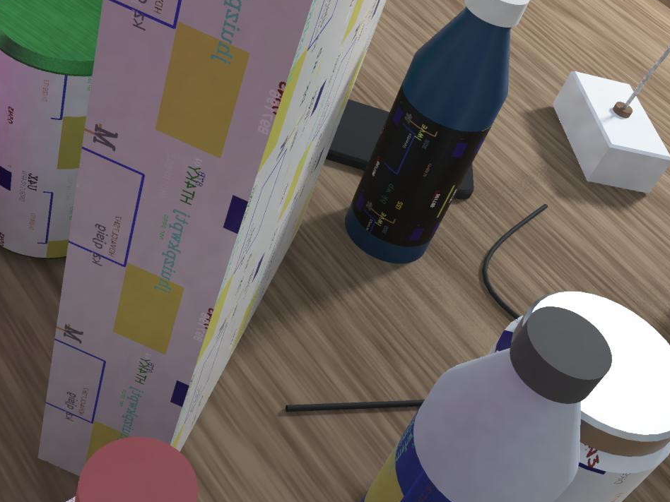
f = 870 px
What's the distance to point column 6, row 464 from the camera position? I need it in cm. 36.3 centimetres.
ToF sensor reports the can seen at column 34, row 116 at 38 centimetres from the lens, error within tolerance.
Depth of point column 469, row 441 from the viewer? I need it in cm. 28.9 centimetres.
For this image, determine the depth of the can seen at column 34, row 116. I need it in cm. 38 centimetres.
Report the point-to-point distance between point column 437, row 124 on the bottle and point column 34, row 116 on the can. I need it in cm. 20.1 centimetres.
